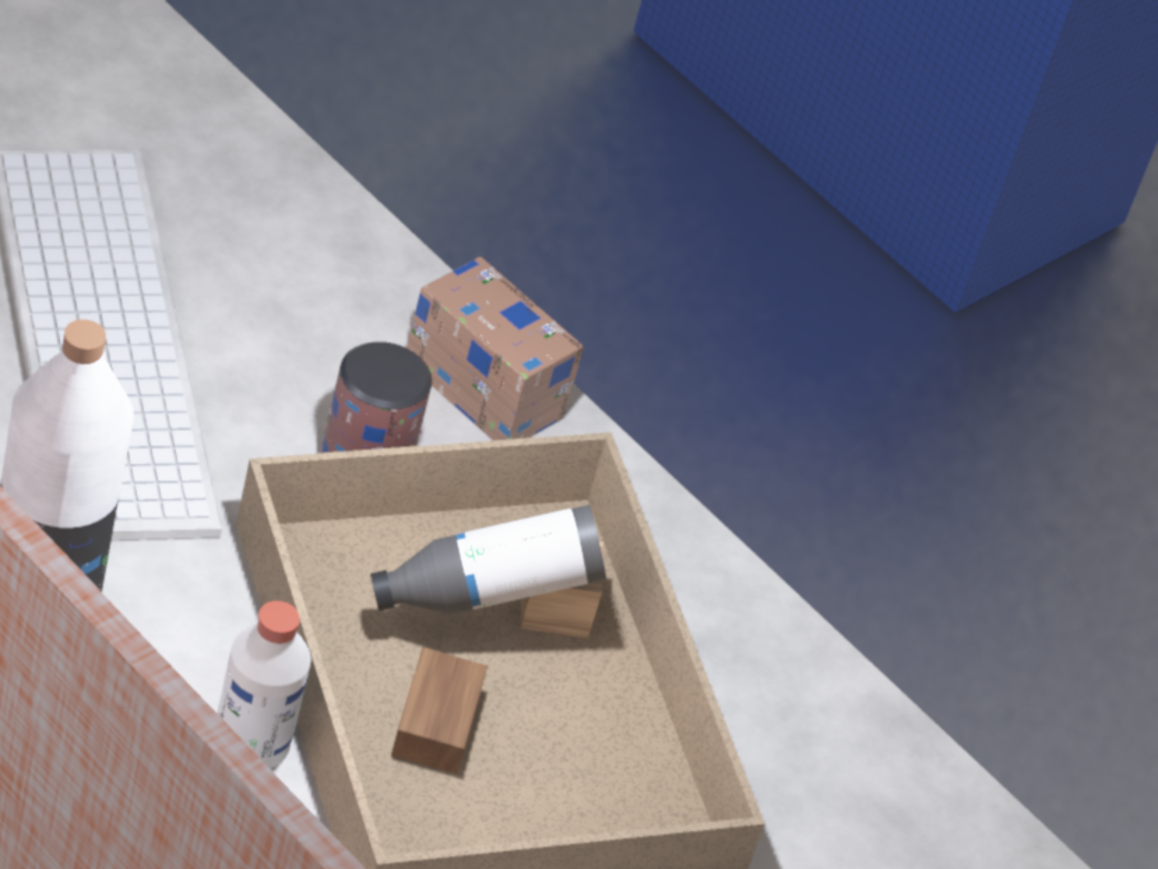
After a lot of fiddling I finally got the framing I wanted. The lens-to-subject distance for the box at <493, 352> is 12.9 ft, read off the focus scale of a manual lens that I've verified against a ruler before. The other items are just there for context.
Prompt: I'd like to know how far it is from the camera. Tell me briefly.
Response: Relative to the camera, the box at <493, 352> sits at a depth of 12.9 ft.

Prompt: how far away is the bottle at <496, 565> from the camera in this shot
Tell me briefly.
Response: The bottle at <496, 565> sits 12.2 ft from the camera.

